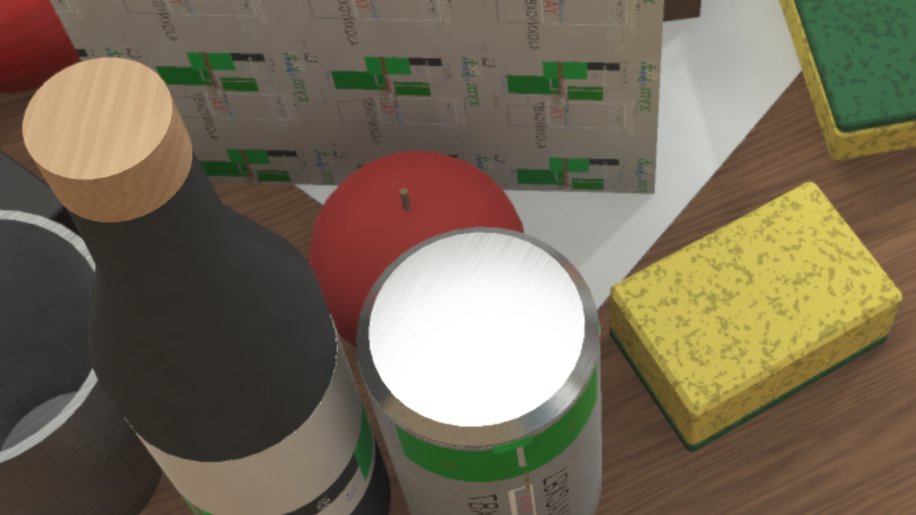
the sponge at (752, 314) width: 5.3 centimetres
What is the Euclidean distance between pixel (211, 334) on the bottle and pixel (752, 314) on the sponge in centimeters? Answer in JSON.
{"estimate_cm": 17.7}

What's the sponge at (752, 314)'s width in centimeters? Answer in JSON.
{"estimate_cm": 5.3}

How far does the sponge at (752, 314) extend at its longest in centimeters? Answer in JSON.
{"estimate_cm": 7.8}

